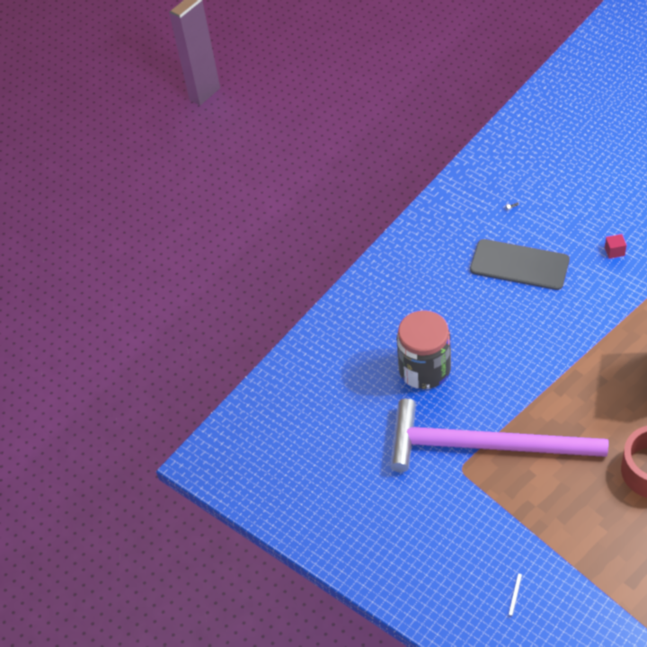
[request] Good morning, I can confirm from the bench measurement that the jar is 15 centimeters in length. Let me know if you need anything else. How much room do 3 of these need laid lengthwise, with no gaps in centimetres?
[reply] 45 cm
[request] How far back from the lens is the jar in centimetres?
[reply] approx. 230 cm
